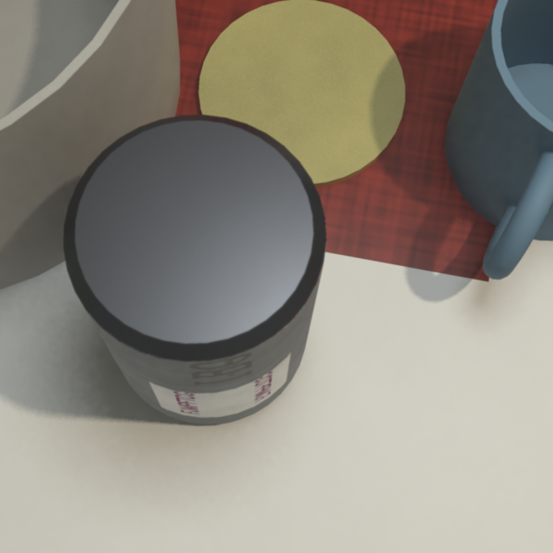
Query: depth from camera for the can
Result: Roughly 263 millimetres.
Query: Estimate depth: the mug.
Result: Roughly 325 millimetres.
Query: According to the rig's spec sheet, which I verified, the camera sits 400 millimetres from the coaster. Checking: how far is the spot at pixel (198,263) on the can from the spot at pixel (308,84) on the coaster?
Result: Roughly 161 millimetres.
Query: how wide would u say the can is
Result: Roughly 73 millimetres.
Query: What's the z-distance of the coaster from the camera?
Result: 400 millimetres.
